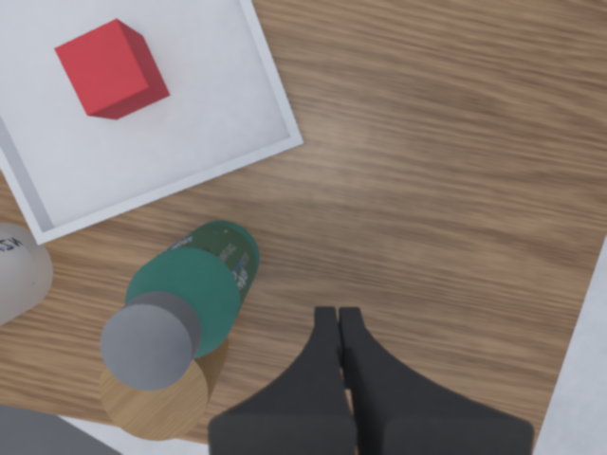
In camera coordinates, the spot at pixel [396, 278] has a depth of 26.1 cm.
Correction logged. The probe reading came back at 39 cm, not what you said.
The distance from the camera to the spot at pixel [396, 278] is 39 cm.
